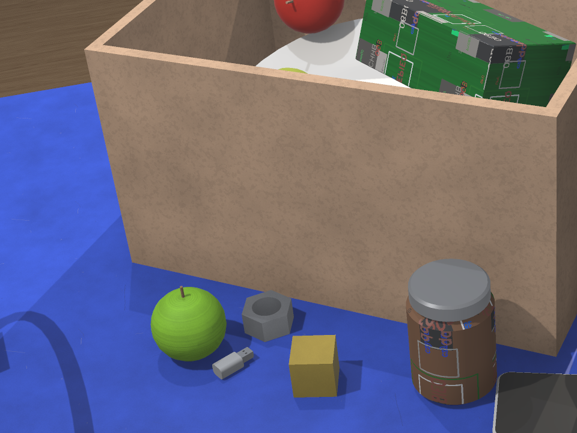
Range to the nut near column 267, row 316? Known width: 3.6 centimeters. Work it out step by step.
Actual size ≈ 3.6 cm (your figure)
Edges: (243, 320), (293, 311)
Size in the image = √((293 - 243)² + (320 - 311)²) = 51 px
Focal length ≈ 1320 px
Distance = focal length × actual size / size in the image = 1320 × 3.6 / 51 = 93.2 cm
